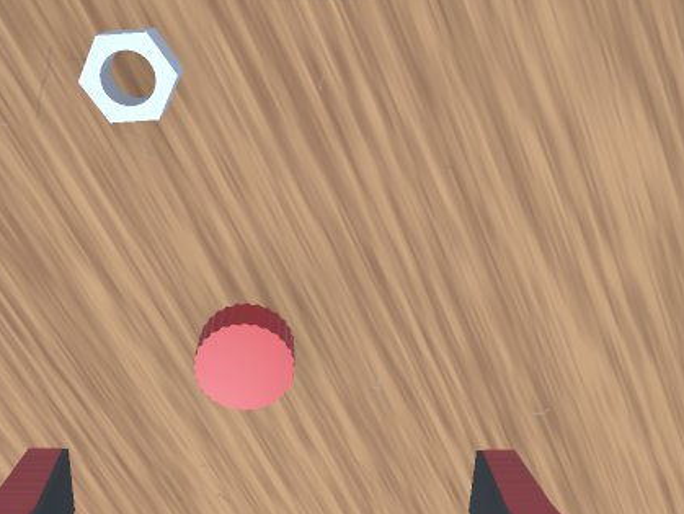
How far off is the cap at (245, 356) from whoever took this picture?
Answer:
7.1 in.
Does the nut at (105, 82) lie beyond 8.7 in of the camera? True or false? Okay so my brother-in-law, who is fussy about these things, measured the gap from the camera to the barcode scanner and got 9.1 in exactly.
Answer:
False
